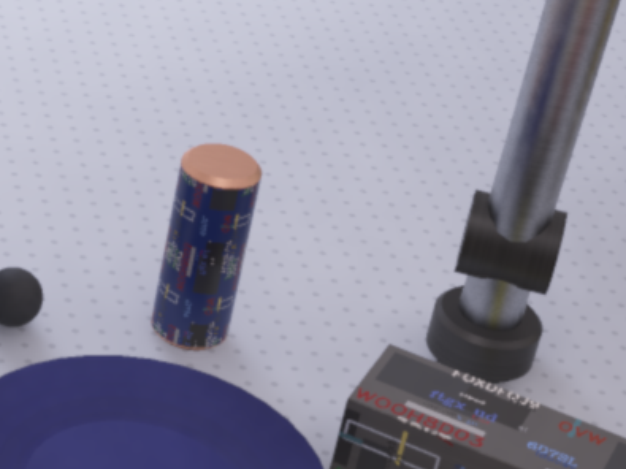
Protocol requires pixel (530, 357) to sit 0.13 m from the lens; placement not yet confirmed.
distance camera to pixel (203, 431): 1.37 m.
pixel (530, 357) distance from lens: 1.5 m.
